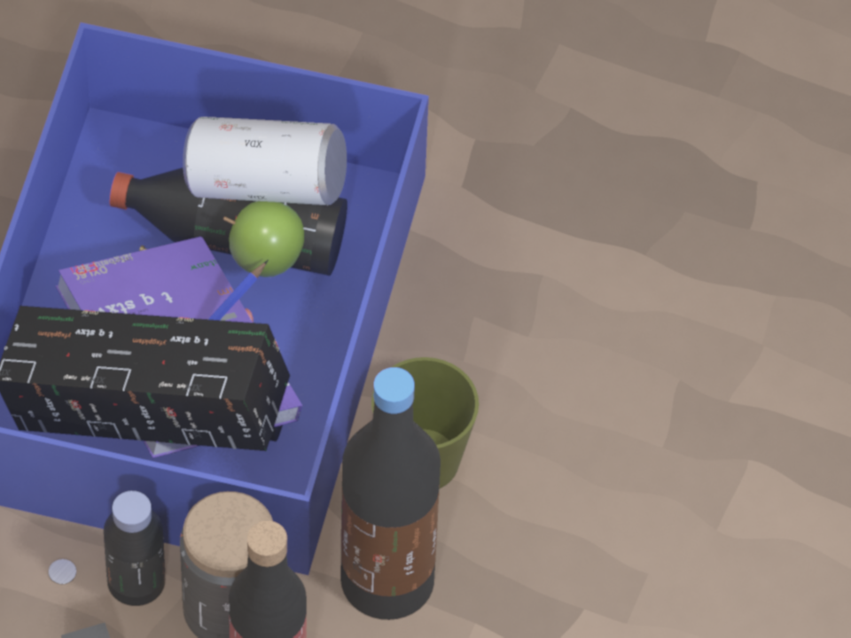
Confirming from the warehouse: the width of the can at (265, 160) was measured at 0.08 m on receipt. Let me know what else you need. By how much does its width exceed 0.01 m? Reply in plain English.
That would be 0.07 m.
